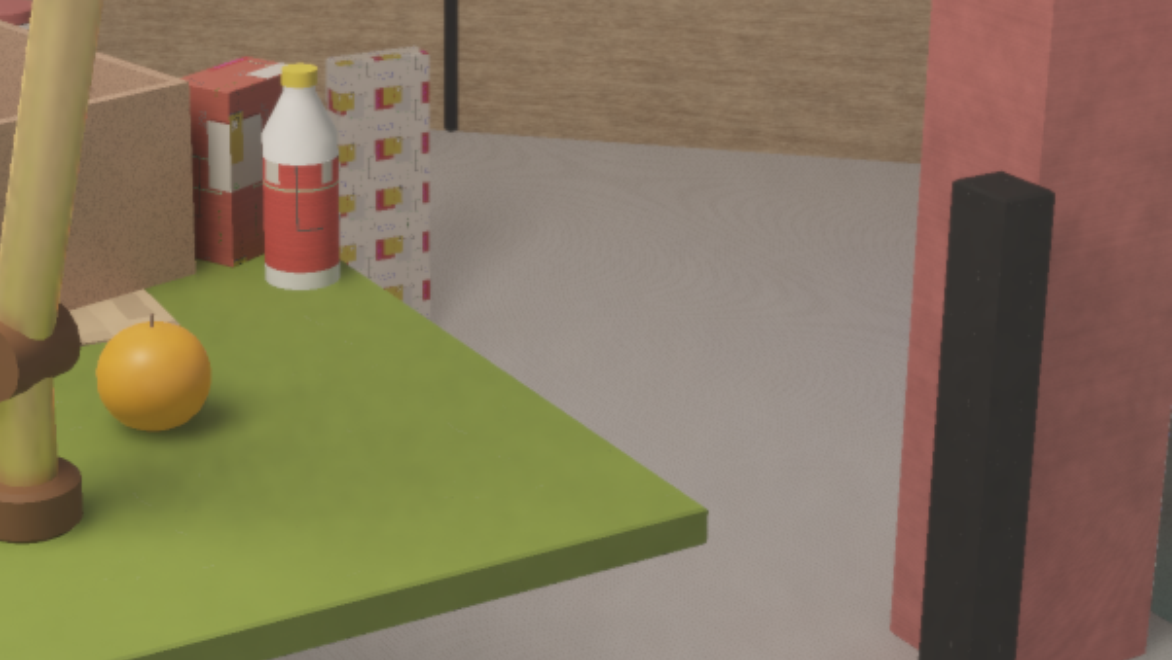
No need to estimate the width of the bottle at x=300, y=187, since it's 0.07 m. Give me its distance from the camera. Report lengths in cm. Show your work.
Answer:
Actual span = 7.0 cm (given)
Endpoints: (263, 177), (337, 176)
Span in pixels = √((337 - 263)² + (177 - 176)²) = 74 px
Focal length ≈ 2250 px
Depth = focal length · actual span / span in pixels = 2250 · 7.0 / 74 = 212.8 cm
